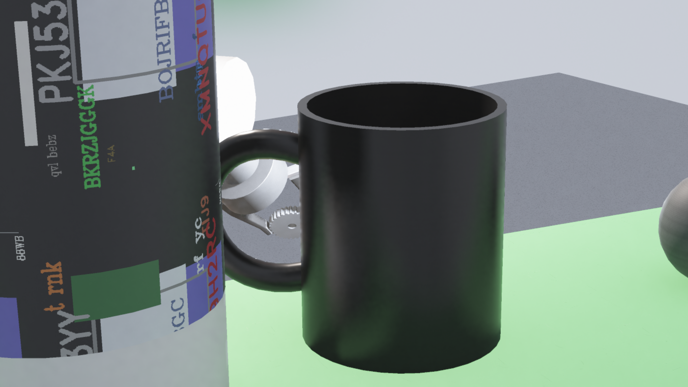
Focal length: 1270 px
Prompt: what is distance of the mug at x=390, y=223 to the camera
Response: 15.1 inches.

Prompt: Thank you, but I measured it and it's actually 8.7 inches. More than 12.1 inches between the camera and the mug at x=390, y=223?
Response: Nope.

